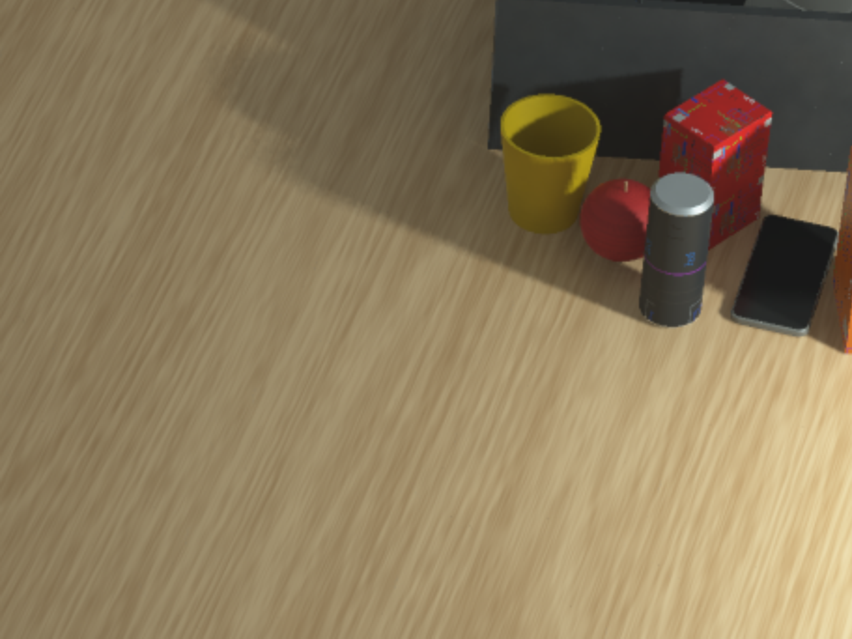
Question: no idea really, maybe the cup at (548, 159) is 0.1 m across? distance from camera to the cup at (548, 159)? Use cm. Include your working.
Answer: True size ≈ 7.3 cm
Opposite edges: (505, 163), (591, 163)
Size in the image = 591 − 505 = 86 px
Focal length ≈ 4740 px
Depth = focal length × true size / size in the image = 4740 × 7.3 / 86 = 402.3 cm
